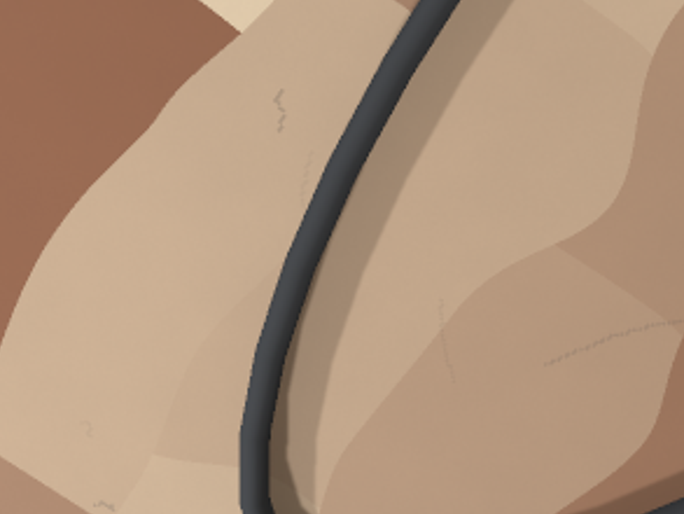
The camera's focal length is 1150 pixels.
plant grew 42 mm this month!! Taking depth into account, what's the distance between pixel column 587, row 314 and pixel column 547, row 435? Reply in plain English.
Pixel column 587, row 314 and pixel column 547, row 435 are 27 mm apart.

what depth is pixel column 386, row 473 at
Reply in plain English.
Pixel column 386, row 473 is at a depth of 237 mm.

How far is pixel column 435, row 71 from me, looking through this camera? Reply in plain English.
Pixel column 435, row 71 has a depth from the camera of 210 mm.

